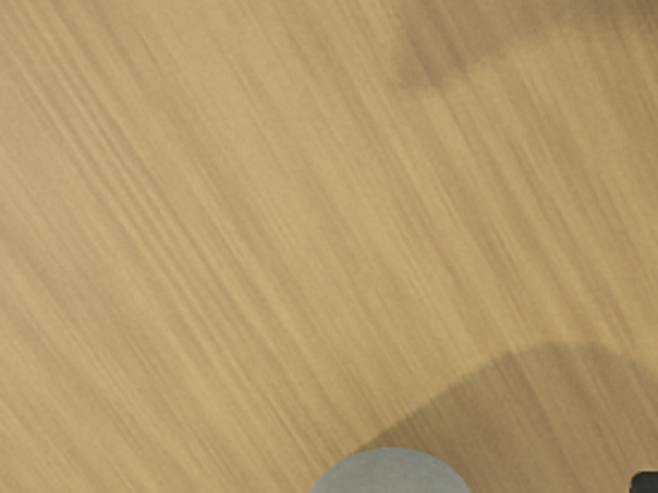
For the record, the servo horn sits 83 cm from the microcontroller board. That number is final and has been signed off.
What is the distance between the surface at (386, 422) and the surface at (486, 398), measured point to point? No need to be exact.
Around 3 cm.
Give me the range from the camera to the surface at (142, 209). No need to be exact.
Around 23 cm.
